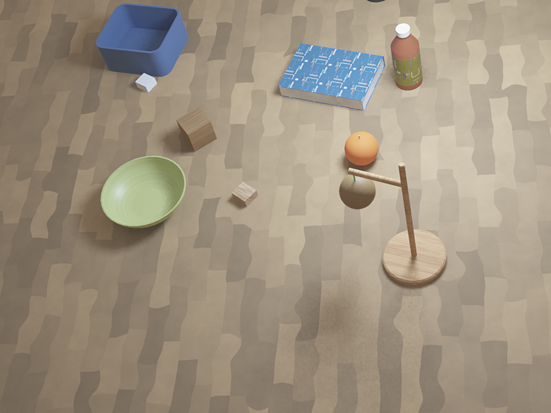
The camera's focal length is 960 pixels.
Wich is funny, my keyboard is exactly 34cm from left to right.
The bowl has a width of 18cm.
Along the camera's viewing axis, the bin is 246cm out.
